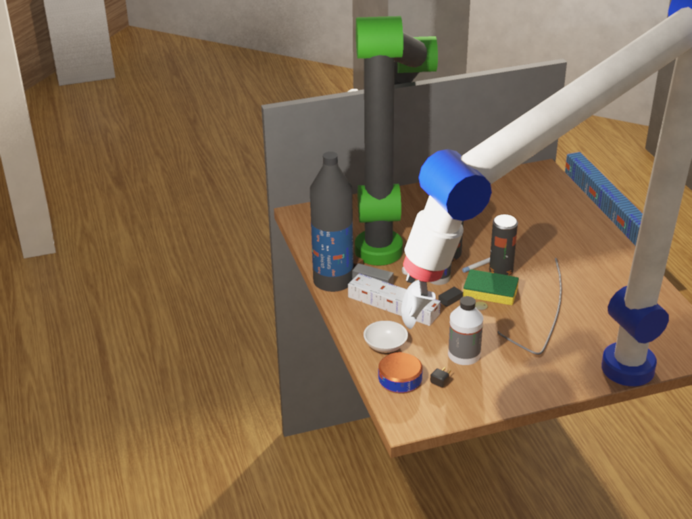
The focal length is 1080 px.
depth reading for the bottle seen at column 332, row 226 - 2.21 metres
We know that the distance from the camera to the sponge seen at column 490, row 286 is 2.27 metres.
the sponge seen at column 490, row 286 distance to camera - 2.27 metres
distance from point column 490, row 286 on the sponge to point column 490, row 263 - 0.09 metres
